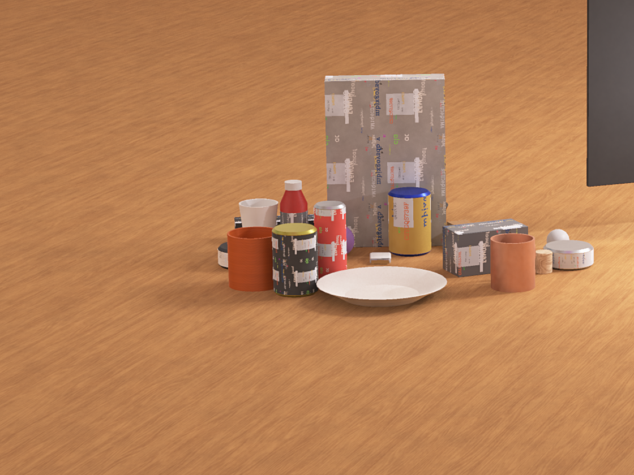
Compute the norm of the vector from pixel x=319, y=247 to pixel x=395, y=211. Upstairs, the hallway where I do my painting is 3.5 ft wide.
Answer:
Approx. 0.7 ft.
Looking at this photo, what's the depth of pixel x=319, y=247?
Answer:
Approx. 12.9 ft.
